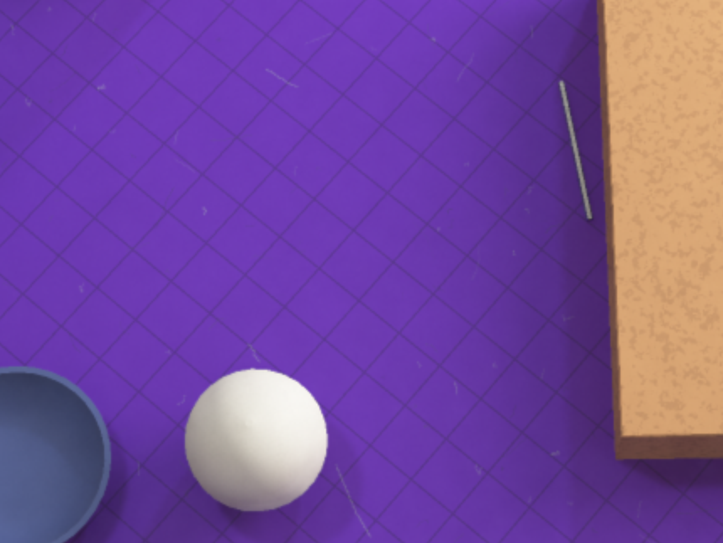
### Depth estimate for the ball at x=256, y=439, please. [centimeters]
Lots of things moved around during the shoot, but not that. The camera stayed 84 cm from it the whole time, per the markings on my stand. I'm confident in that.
84 cm

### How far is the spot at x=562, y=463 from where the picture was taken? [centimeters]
88.8 cm

